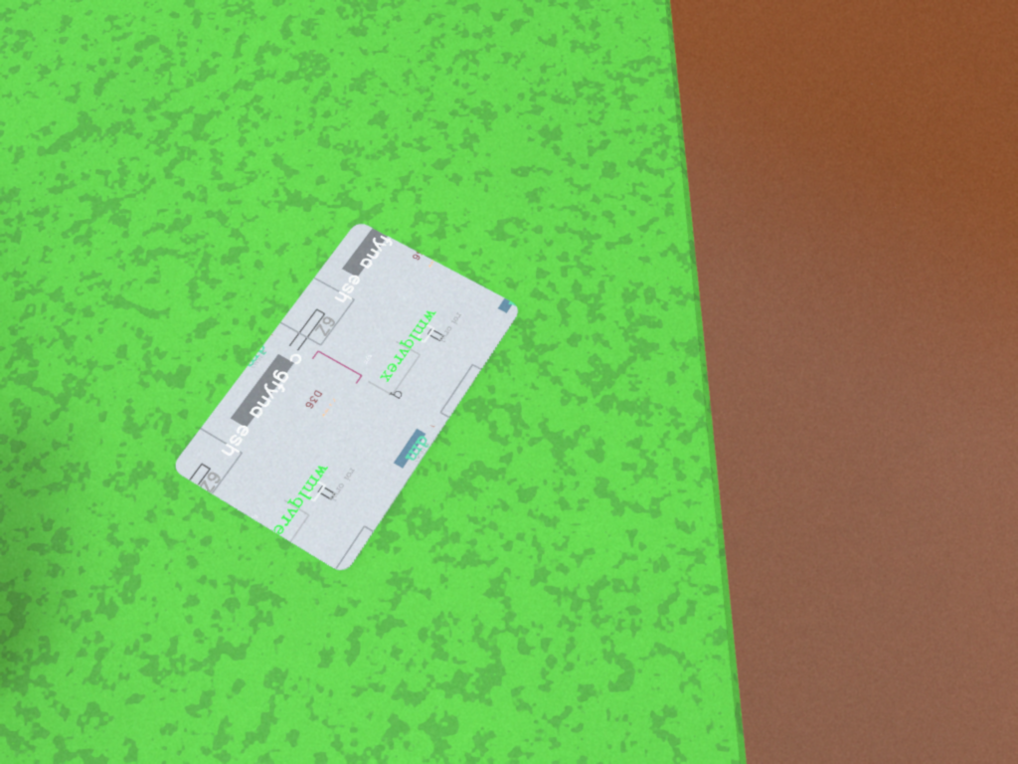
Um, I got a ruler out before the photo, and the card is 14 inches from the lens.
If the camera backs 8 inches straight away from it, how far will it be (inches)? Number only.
22
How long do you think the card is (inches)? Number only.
4
